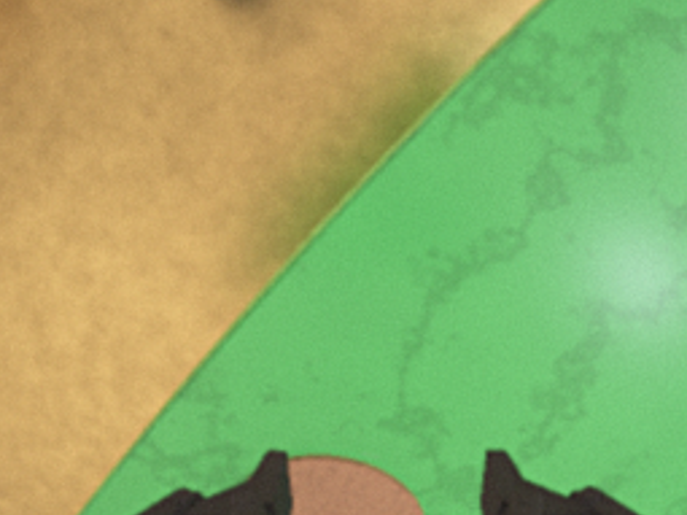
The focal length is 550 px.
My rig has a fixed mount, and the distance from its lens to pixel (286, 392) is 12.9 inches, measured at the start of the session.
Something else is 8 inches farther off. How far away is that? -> 20.9 inches
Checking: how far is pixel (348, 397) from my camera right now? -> ~12.8 inches
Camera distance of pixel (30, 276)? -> ~62 inches
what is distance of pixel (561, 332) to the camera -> ~11.8 inches
